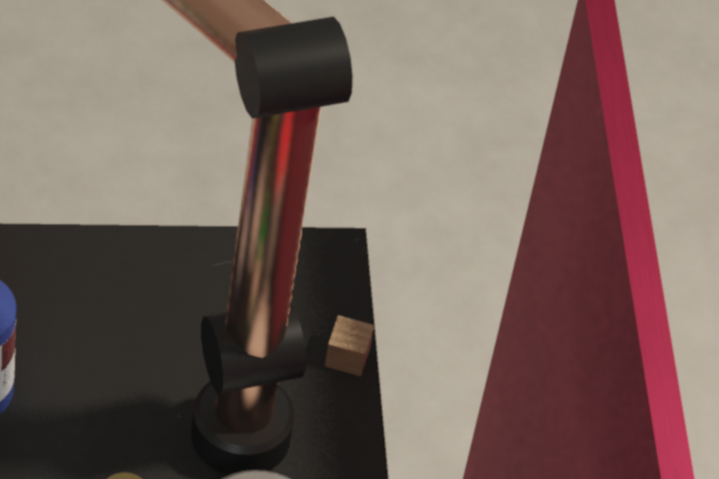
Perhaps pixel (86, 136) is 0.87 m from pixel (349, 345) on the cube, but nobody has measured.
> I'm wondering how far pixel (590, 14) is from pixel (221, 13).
around 0.32 m
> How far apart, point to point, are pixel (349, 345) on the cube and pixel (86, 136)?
around 1.12 m
